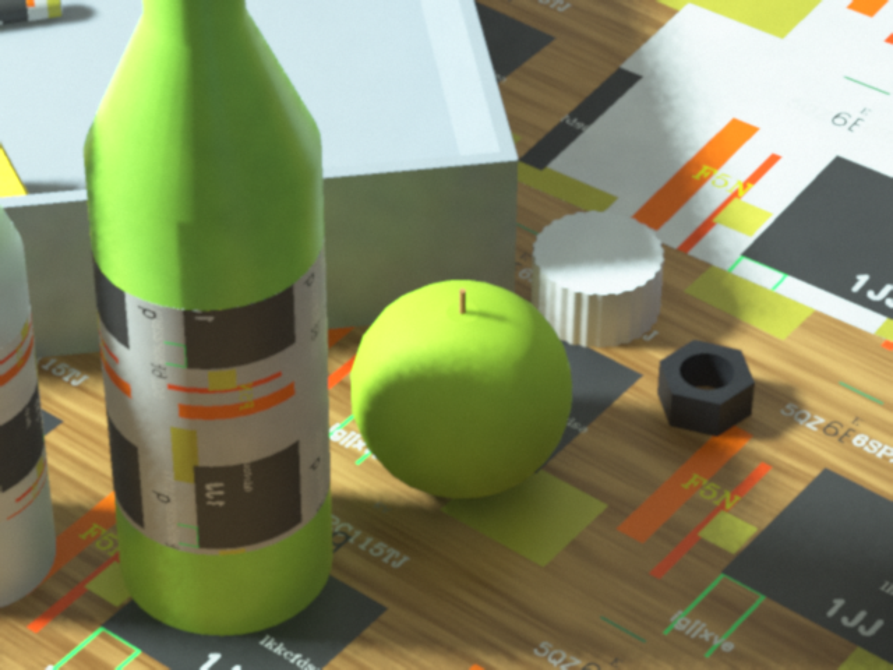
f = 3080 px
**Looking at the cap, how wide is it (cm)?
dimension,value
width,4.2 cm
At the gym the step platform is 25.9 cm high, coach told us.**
4.2 centimeters

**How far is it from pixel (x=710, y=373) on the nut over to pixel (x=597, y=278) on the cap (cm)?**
roughly 4.8 centimeters

